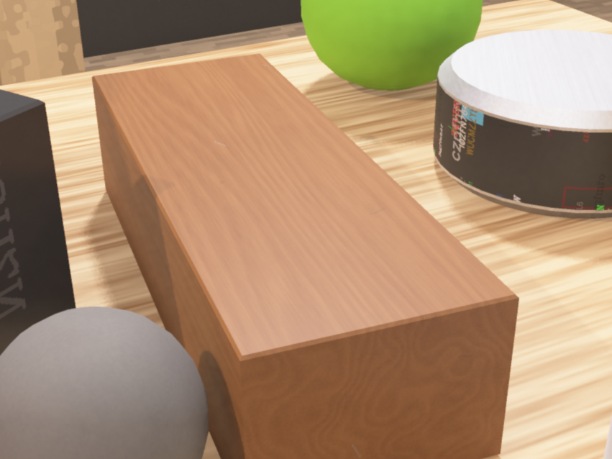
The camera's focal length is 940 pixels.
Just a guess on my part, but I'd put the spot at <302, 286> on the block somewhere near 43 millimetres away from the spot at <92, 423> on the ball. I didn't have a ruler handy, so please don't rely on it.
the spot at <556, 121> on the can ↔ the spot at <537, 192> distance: 23 millimetres
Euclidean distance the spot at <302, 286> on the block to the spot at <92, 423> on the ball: 49 millimetres
